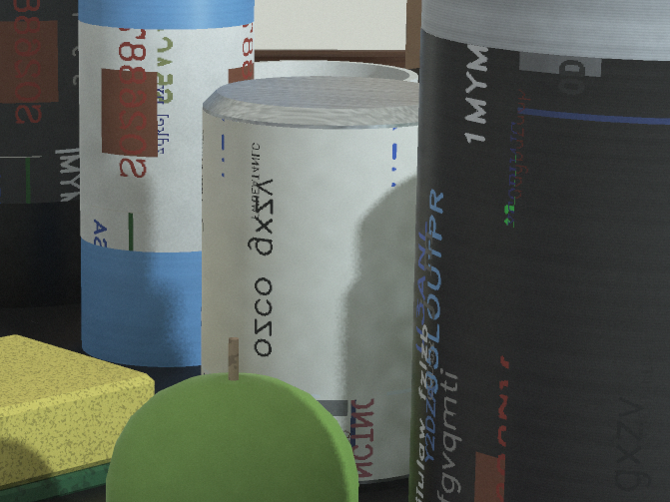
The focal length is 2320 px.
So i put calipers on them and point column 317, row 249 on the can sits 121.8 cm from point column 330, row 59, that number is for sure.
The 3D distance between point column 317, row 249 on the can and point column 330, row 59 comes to 121.8 cm.
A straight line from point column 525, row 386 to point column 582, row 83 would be 3.9 cm long.
